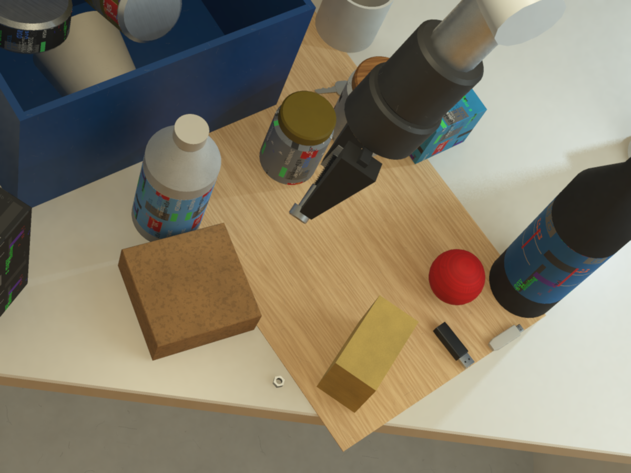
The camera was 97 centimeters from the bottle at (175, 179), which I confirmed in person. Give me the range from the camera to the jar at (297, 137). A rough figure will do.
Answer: Approximately 106 centimeters.
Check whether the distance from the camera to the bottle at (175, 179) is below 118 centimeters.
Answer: Yep.
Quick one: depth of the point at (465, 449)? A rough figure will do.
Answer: Approximately 173 centimeters.
